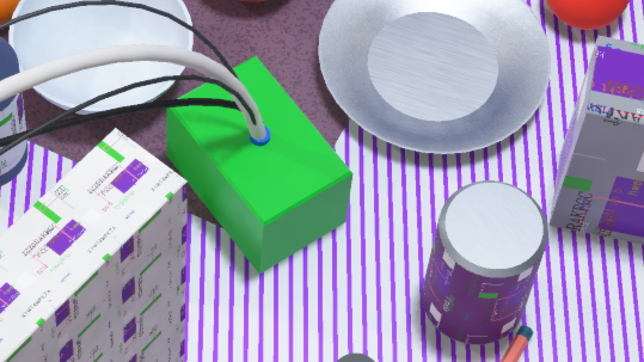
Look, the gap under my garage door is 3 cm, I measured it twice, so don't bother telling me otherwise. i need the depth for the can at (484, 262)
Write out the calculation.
Physical span ≈ 7.2 cm
Edge pixels: (431, 247), (535, 277)
Span in pixels = √((535 - 431)² + (277 - 247)²) = 108 px
Focal length ≈ 1990 px
Distance from the camera = focal length · physical span / span in pixels = 1990 · 7.2 / 108 = 132.7 cm
